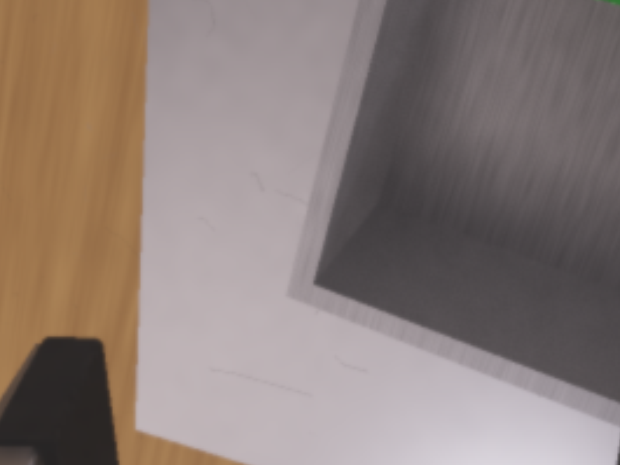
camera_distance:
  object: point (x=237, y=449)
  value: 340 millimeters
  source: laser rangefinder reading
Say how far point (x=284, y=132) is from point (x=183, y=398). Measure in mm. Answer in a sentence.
The vector from point (x=284, y=132) to point (x=183, y=398) has a length of 112 millimeters.
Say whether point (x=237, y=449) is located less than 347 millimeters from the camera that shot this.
yes
